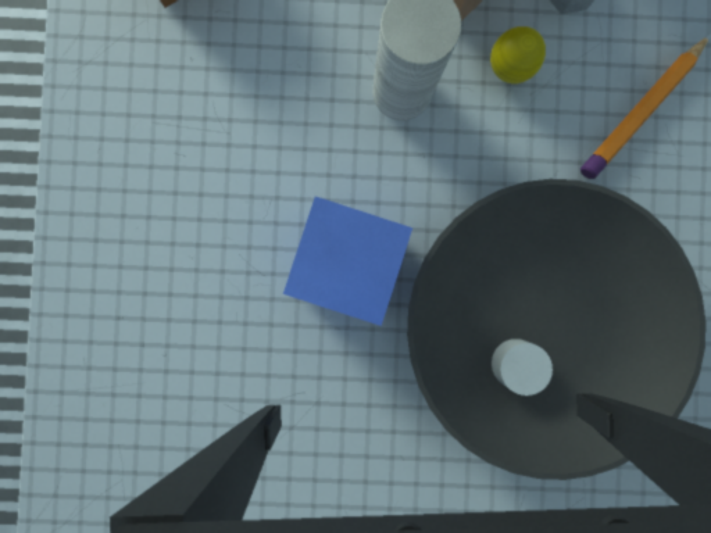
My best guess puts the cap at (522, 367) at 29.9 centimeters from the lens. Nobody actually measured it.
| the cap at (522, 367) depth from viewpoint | 22.8 centimeters |
